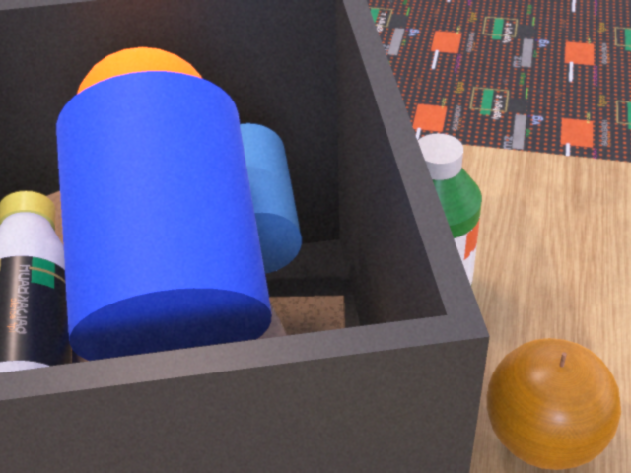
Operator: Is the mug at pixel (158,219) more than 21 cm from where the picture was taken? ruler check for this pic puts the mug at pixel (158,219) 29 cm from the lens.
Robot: yes
